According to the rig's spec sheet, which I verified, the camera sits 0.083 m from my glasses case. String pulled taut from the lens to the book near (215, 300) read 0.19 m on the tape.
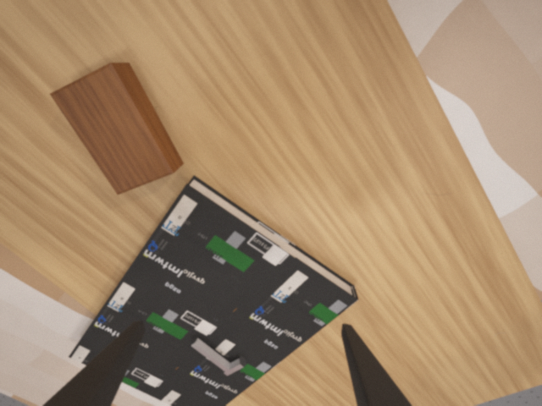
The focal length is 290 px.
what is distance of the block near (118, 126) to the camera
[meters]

0.138 m

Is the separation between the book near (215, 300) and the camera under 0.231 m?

Yes

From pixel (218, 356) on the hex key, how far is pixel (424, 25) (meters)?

0.232 m

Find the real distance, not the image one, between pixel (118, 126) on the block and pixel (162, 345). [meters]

0.16 m

